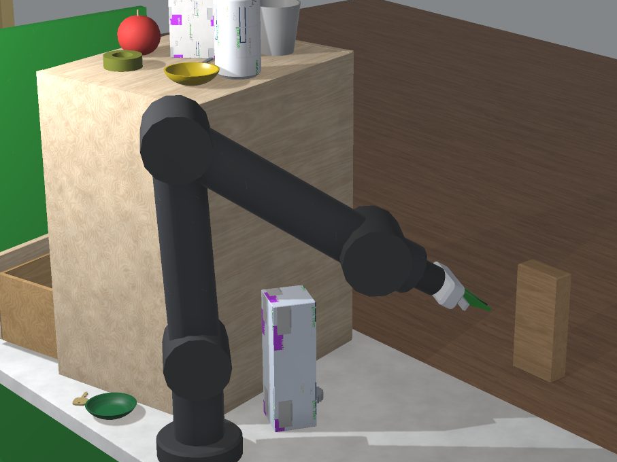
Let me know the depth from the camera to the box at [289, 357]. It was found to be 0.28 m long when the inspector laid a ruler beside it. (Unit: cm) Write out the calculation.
Physical size = 28.0 cm (your figure)
Edges: (288, 287), (291, 429)
Size in the image = sqrt((291 - 288)^2 + (429 - 287)^2) = 142 px
Focal length: about 1550 px
Distance = focal length * physical size / size in the image = 1550 * 28.0 / 142 = 305.6 cm
